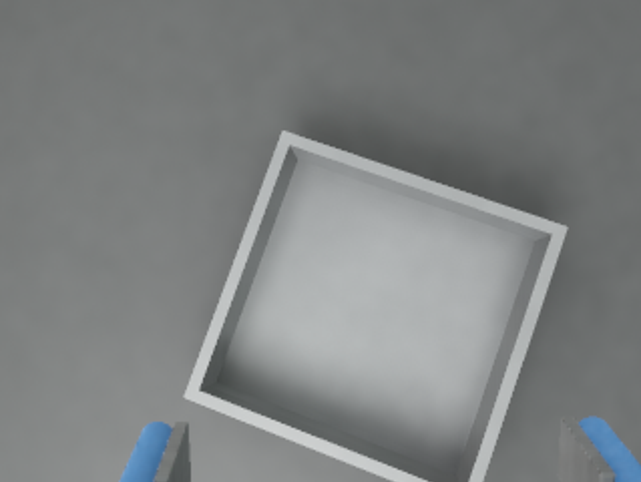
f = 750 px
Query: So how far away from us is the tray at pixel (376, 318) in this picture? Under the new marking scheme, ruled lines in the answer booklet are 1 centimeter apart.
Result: 36.3 centimeters
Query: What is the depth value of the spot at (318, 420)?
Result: 36.1 centimeters
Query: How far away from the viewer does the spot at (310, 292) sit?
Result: 36.6 centimeters
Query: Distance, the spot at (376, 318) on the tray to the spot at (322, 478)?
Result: 8 centimeters
